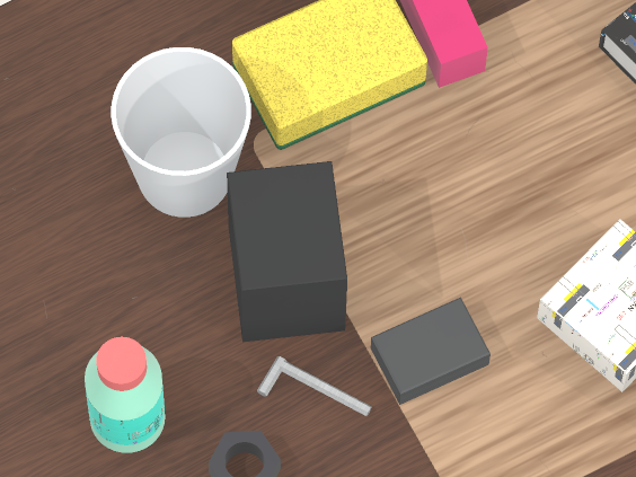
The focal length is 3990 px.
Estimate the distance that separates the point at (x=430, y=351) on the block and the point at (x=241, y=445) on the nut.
0.13 m
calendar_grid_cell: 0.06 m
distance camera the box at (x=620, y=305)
2.47 m
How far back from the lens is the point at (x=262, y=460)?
2.47 m
